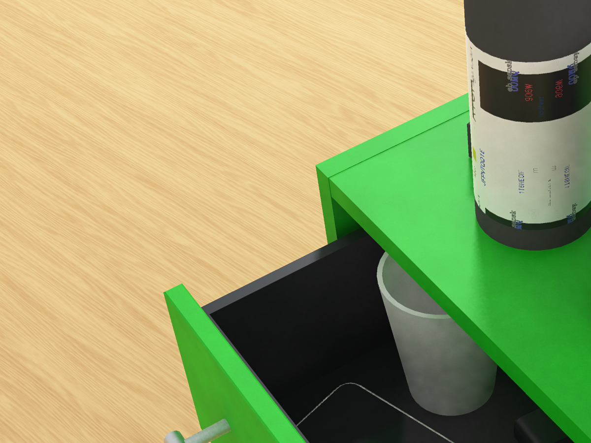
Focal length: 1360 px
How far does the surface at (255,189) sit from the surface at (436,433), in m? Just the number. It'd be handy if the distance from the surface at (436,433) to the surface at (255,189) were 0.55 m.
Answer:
0.484
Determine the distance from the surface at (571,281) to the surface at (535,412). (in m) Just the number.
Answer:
0.119
